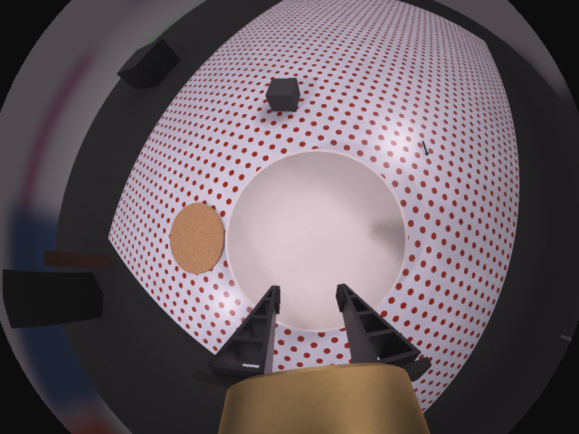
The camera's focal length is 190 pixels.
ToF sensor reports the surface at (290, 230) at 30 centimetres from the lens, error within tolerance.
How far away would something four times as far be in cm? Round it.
120 centimetres
